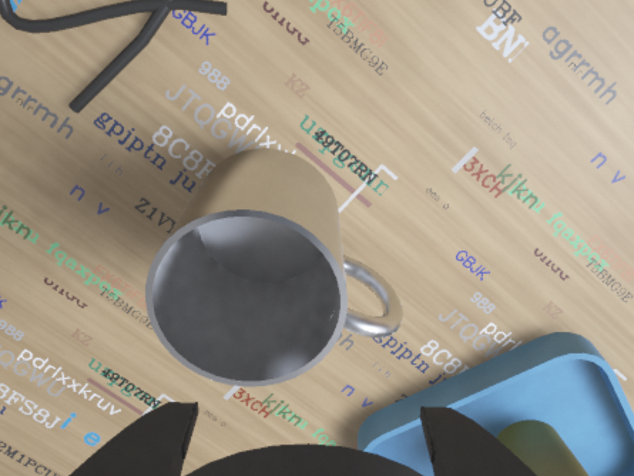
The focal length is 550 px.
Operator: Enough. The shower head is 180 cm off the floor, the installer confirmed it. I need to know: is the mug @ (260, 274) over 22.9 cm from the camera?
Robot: Yes
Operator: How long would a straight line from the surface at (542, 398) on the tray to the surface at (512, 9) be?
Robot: 24.9 cm
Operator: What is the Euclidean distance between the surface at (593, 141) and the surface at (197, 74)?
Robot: They're about 22.2 cm apart.
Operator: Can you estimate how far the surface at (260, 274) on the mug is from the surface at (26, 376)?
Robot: Looks like 17.5 cm.
